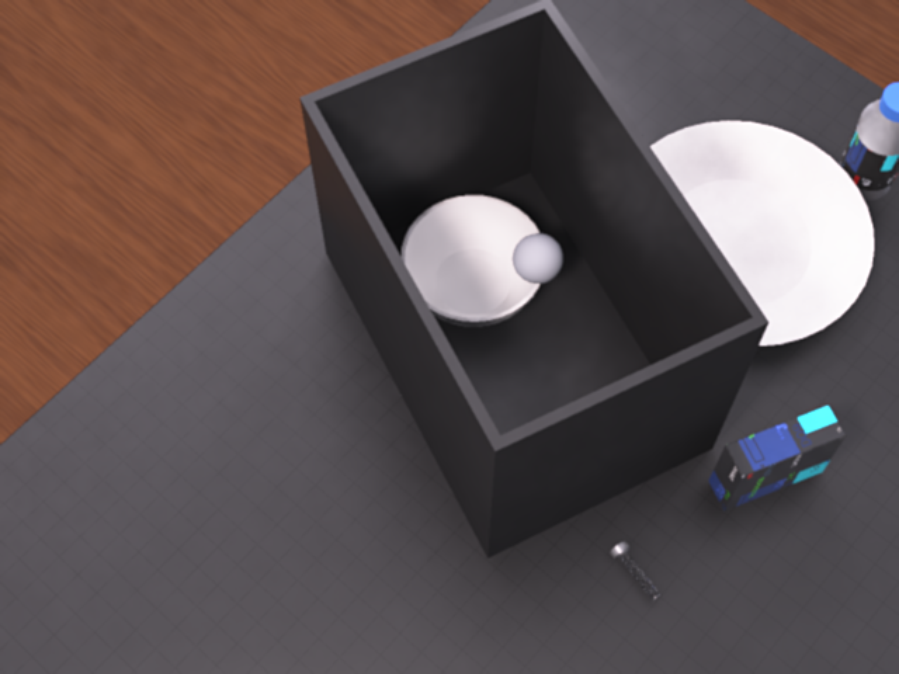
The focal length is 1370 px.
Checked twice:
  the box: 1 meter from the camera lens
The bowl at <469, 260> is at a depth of 1.15 meters.
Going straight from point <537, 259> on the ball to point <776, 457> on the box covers 0.23 meters.
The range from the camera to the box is 1 meter.
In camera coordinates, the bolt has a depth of 1.03 meters.
